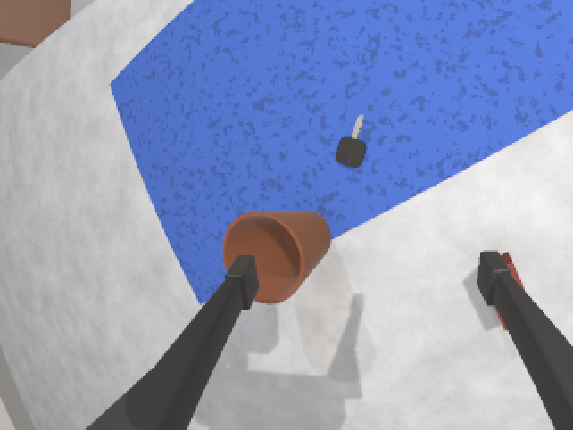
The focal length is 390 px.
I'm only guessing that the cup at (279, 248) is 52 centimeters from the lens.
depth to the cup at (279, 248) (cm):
39
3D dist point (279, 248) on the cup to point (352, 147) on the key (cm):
13
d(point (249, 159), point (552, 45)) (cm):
33
